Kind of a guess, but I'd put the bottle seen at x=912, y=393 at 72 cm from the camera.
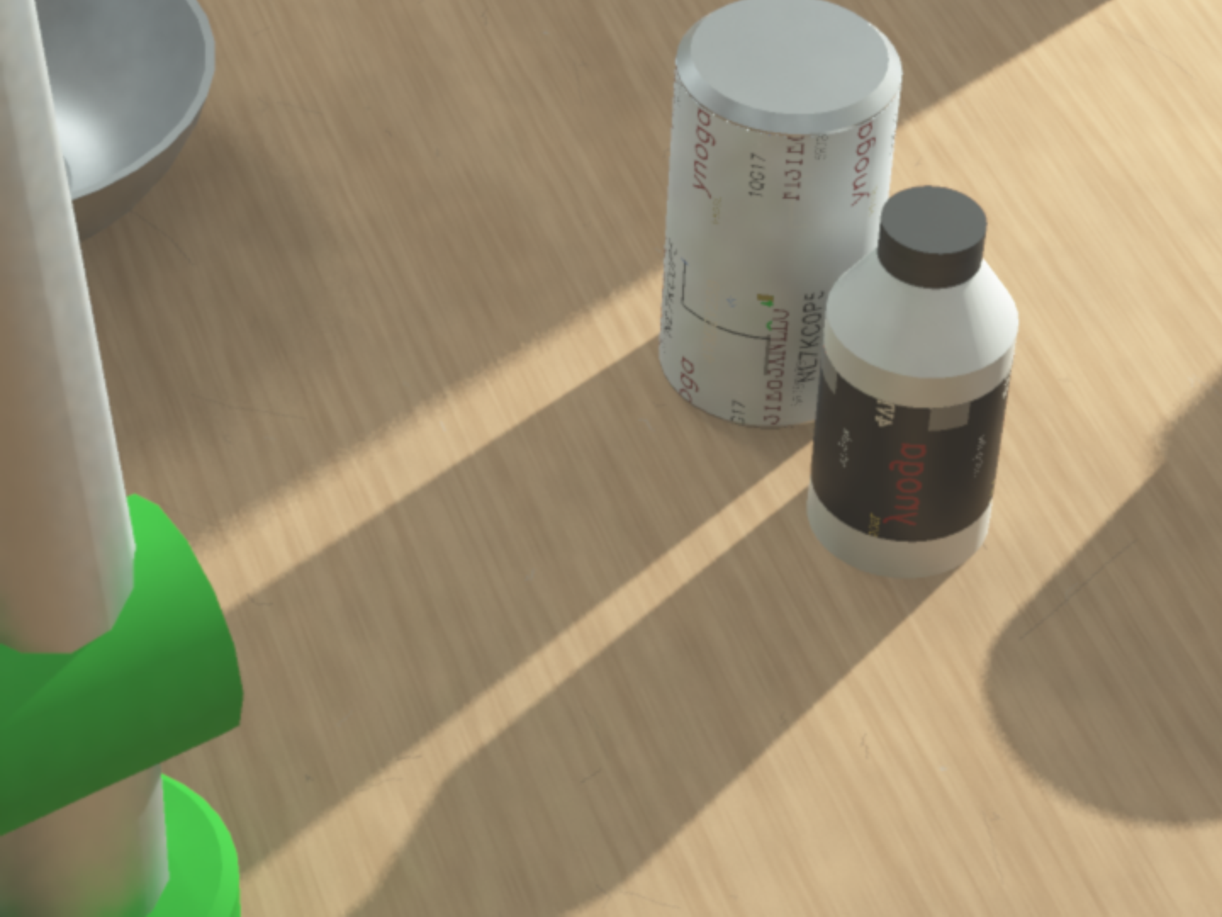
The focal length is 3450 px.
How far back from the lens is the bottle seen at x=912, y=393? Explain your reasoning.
Actual size ≈ 5.4 cm
Opposite edges: (820, 369), (1007, 393)
Apparent size = √((1007 - 820)² + (393 - 369)²) = 189 px
Depth = focal length × actual size / apparent size = 3450 × 5.4 / 189 = 98.6 cm
